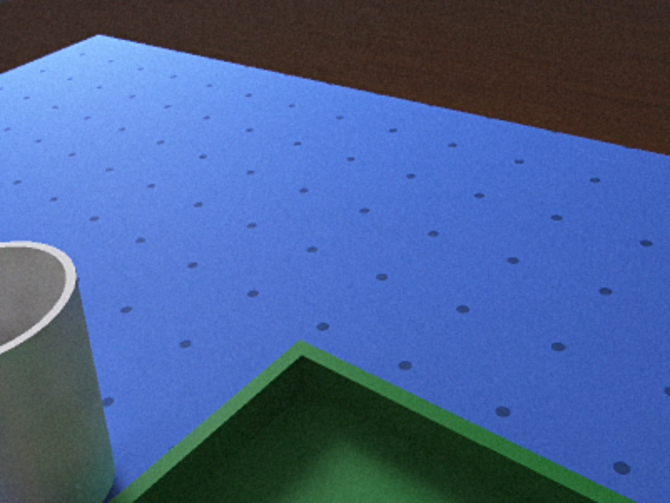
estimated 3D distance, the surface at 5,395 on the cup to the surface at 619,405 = 21.3 centimeters
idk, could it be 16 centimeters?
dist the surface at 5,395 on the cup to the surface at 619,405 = 21.3 centimeters
